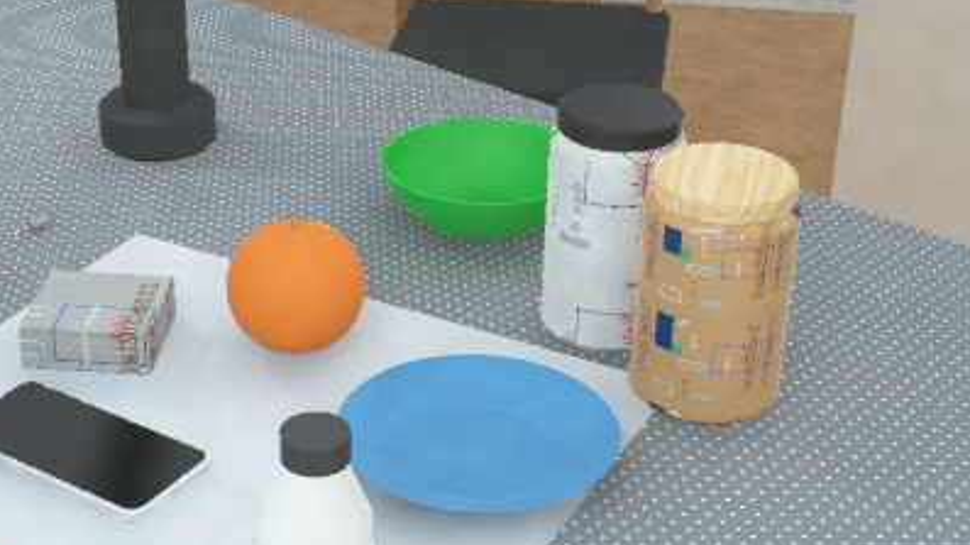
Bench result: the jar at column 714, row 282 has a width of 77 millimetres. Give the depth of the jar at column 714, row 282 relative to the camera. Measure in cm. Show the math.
Physical size ≈ 7.7 cm (from the question)
Endpoints: (638, 277), (789, 290)
Size in the image = √((789 − 638)² + (290 − 277)²) = 152 px
Focal length ≈ 1700 px
Distance = focal length × physical size ÷ size in the image = 1700 × 7.7 ÷ 152 = 86.1 cm
